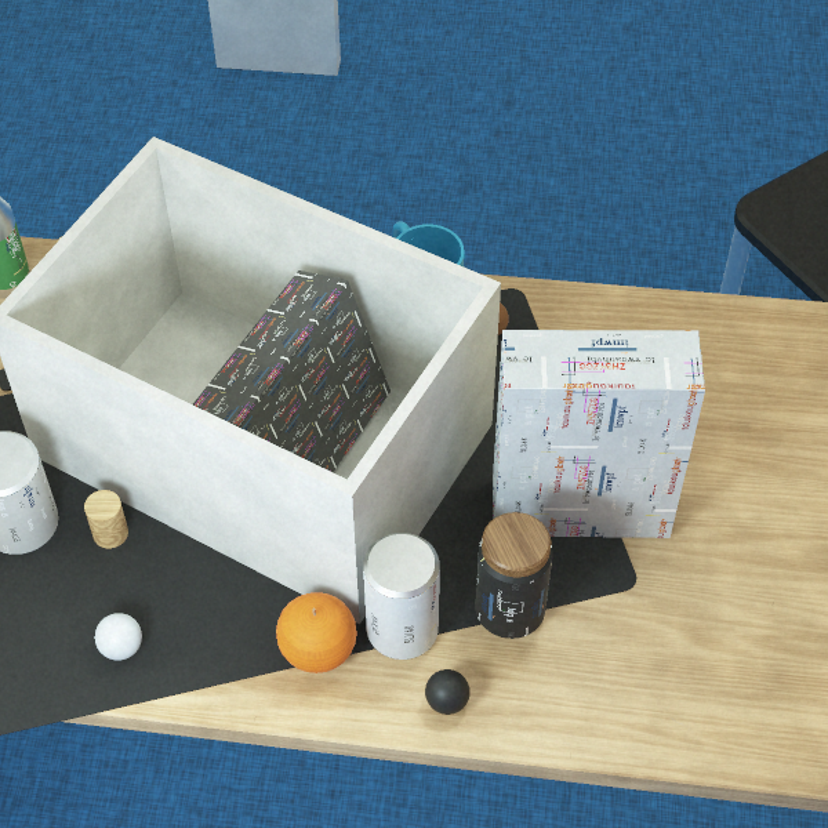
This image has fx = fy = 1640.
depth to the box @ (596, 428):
4.7 ft
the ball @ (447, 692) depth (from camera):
4.7 ft
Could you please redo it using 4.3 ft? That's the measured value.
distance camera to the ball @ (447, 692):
4.3 ft
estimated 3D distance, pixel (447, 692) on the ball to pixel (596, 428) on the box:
0.8 ft
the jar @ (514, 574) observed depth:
4.2 ft
